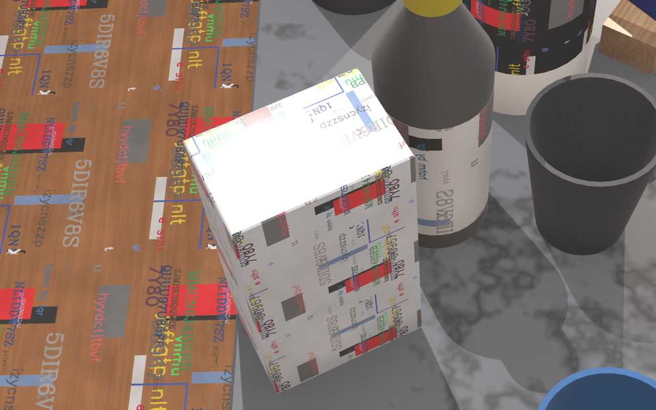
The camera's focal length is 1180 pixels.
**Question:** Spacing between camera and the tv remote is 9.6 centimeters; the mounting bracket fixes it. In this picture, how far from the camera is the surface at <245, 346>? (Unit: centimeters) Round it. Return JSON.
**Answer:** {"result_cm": 67}

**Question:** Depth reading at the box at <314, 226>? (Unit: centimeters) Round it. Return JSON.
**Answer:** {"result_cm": 54}

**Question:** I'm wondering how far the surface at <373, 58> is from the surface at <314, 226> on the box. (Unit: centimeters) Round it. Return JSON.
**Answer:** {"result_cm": 11}

